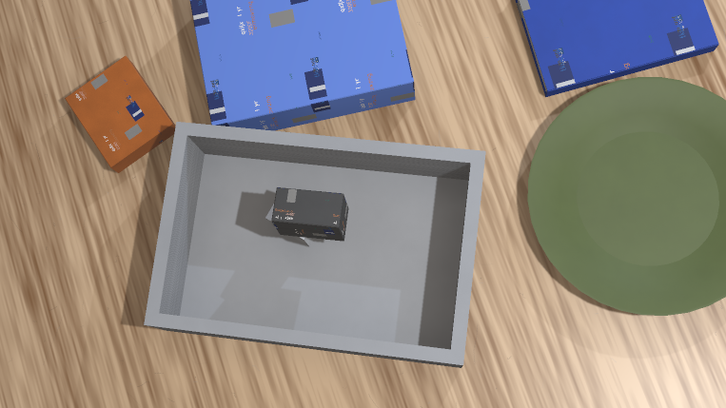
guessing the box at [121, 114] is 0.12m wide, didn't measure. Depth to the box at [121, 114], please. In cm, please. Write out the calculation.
Actual size: about 8.0 cm
Opposite edges: (89, 136), (152, 93)
Size in the image = sqrt((152 - 89)^2 + (136 - 93)^2) = 76 px
Focal length: about 950 px
Distance = focal length * actual size / size in the image = 950 * 8.0 / 76 = 100.0 cm
